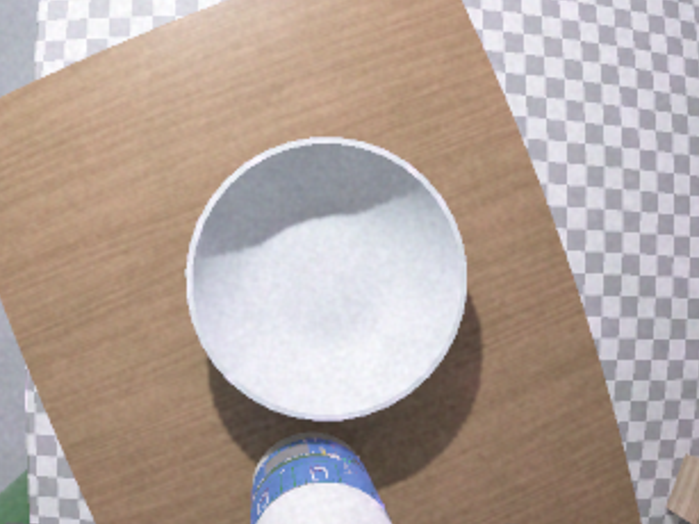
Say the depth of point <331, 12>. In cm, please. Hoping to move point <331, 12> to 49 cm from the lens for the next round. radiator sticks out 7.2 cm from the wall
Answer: 39.2
